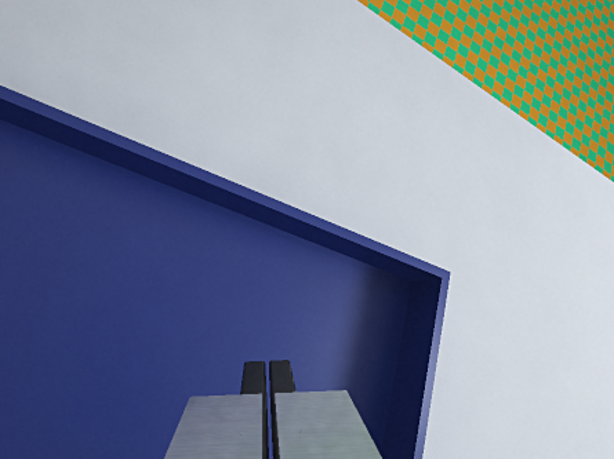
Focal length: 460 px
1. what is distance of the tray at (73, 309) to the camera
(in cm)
22.3 centimeters or so.
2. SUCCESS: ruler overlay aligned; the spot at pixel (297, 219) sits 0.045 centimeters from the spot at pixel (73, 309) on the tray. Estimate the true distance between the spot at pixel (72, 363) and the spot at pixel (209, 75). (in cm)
It's about 18.7 centimeters.
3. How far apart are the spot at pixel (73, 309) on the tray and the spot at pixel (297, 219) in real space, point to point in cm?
Roughly 12.9 centimeters. The 0.045 centimeters figure must have the wrong number or unit.
